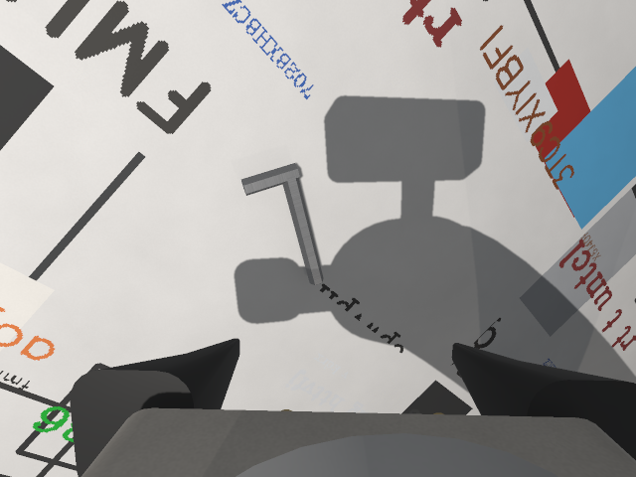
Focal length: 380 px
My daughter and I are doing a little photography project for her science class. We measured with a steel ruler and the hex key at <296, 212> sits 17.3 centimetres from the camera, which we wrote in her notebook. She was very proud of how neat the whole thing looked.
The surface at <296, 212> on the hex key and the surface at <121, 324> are 9.6 centimetres apart.
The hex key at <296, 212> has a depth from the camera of 17.3 centimetres.
